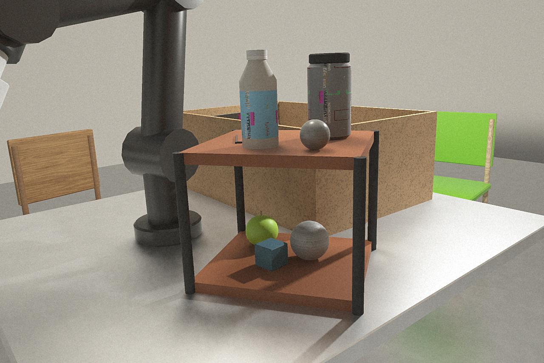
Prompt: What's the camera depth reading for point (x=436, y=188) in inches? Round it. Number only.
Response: 97

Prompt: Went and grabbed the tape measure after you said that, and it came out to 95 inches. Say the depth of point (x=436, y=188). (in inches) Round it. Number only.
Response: 95

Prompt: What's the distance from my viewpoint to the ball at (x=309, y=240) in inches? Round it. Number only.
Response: 28

